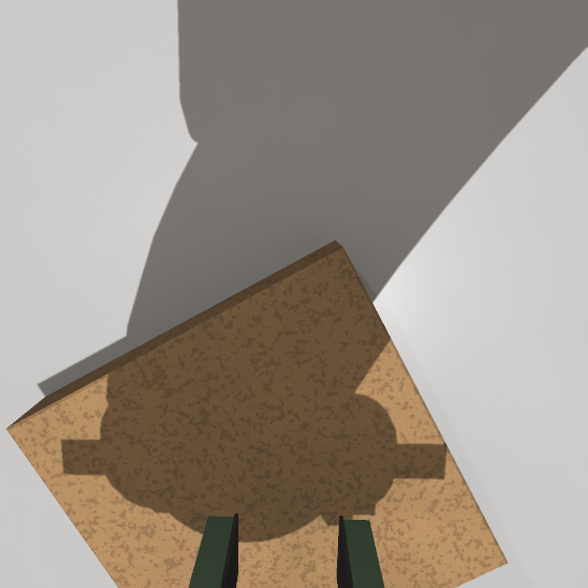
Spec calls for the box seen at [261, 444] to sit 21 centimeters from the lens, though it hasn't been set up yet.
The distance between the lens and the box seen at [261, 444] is 15 centimeters.
